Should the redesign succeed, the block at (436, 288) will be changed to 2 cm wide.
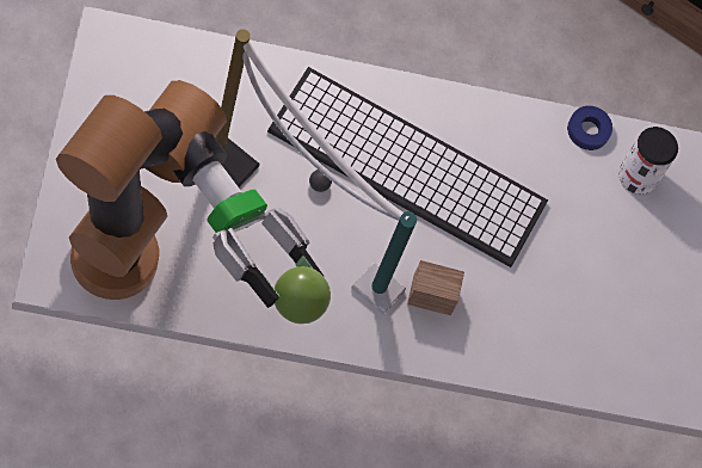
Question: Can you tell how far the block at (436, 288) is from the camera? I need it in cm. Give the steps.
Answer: Real size ≈ 7.4 cm
Edges: (412, 281), (459, 294)
Size in pixels = √((459 − 412)² + (294 − 281)²) = 49 px
Focal length ≈ 2130 px
Depth = focal length × real size / size in pixels = 2130 × 7.4 / 49 = 321.7 cm
